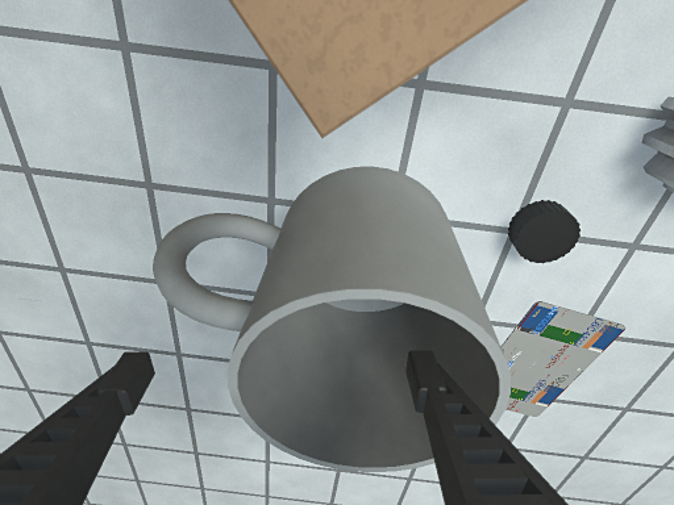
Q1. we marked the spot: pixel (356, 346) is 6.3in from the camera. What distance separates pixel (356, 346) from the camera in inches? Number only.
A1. 6.3

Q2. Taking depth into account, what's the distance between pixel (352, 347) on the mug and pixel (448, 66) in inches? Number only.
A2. 4.4

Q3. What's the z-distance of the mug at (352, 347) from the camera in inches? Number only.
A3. 6.3

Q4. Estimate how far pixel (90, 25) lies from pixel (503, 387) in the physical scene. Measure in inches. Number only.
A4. 6.6

